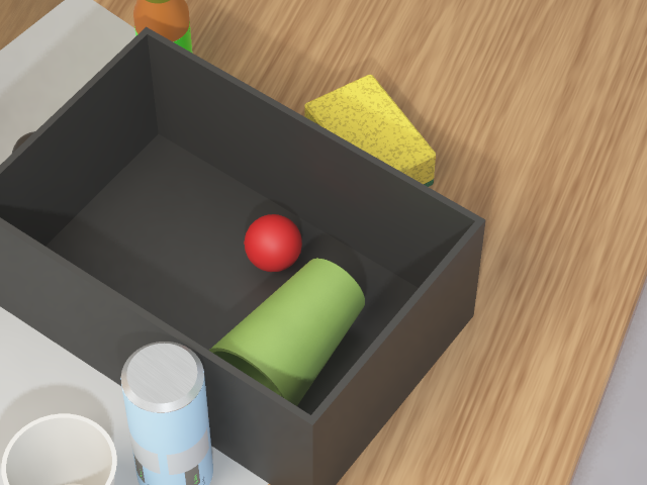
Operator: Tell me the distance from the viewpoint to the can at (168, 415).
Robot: about 115.5cm
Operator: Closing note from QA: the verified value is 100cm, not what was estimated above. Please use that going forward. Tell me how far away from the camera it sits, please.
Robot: 100cm
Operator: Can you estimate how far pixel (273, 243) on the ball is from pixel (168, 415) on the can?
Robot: about 19cm
